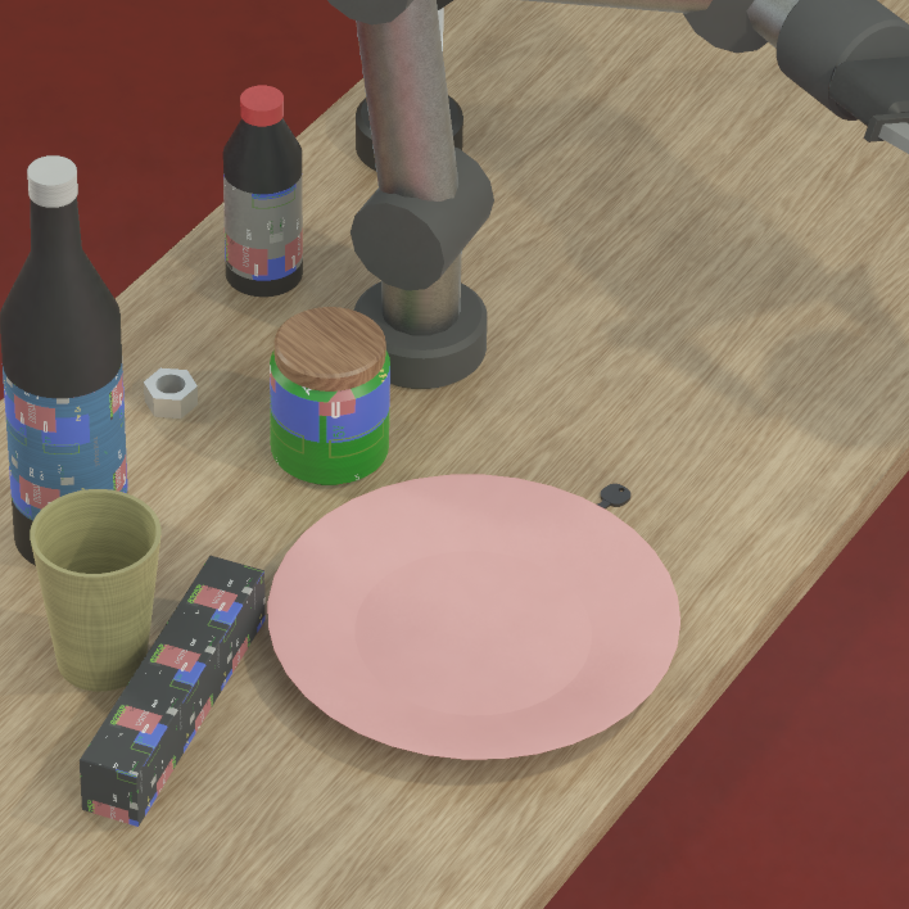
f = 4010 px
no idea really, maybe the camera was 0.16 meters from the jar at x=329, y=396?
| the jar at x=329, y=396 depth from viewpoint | 2.63 meters |
